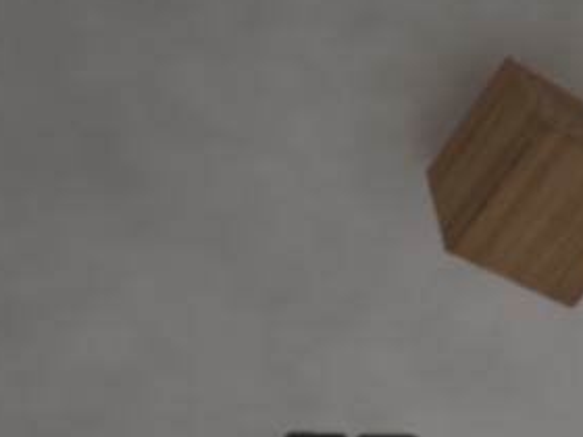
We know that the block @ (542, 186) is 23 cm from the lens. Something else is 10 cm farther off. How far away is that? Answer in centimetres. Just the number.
33
